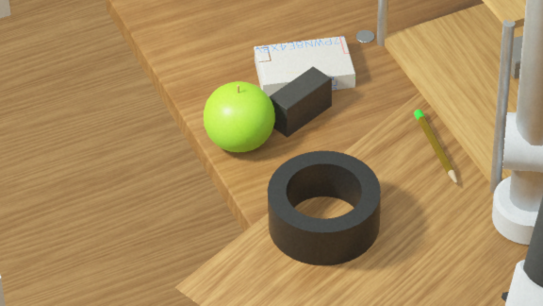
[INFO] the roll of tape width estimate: 0.11 meters.
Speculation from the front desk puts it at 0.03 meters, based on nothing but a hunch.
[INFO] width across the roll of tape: 0.11 meters.
